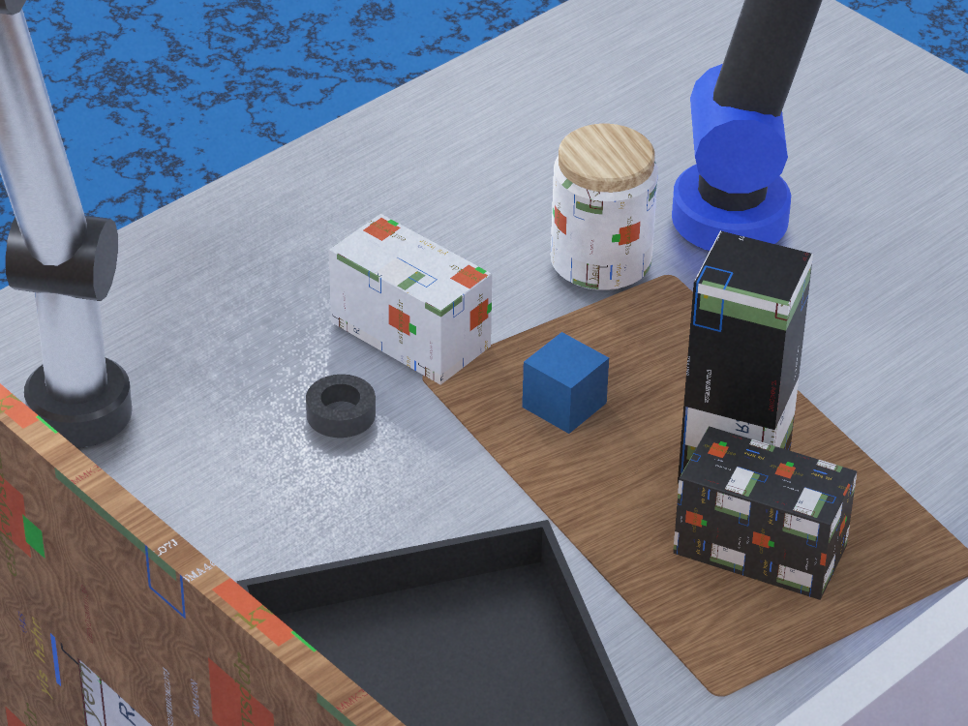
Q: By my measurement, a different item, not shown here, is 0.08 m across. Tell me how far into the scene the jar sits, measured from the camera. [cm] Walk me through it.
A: True span ≈ 8.6 cm
Edge pixels: (553, 204), (654, 209)
Span in pixels = √((654 − 553)² + (209 − 204)²) = 101 px
Focal length ≈ 2710 px
Depth = focal length × true span / span in pixels = 2710 × 8.6 / 101 = 230.8 cm
